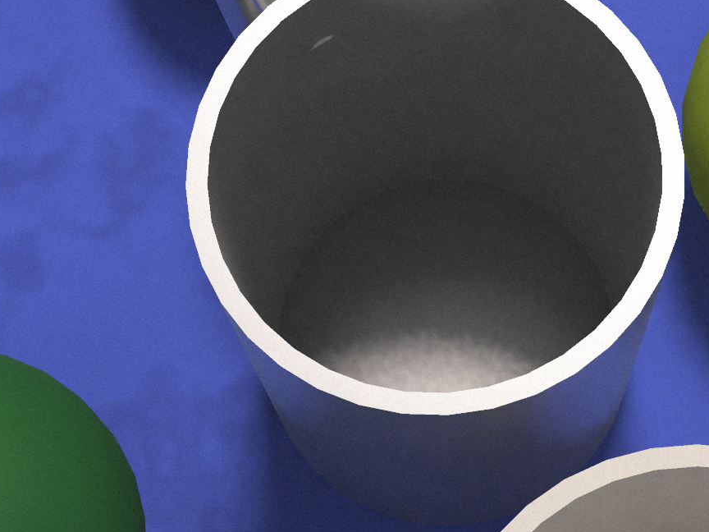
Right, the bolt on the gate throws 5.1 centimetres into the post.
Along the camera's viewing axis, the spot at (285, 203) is 32 centimetres out.
